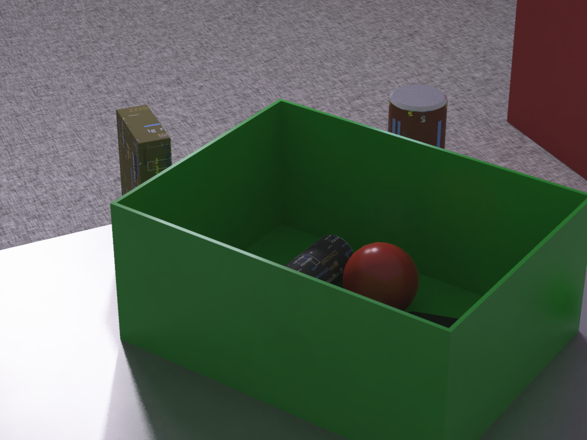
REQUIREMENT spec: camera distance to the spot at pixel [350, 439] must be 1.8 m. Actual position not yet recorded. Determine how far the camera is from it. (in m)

1.42 m

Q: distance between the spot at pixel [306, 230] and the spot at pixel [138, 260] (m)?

0.31 m

